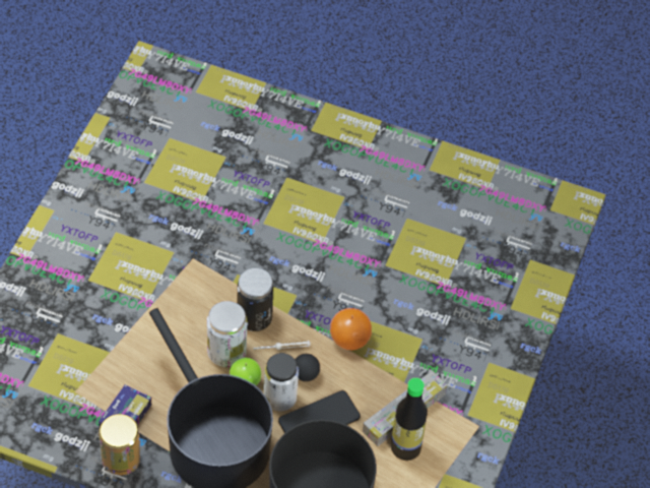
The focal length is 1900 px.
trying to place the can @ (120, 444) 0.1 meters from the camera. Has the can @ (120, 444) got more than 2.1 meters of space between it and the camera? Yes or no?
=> yes
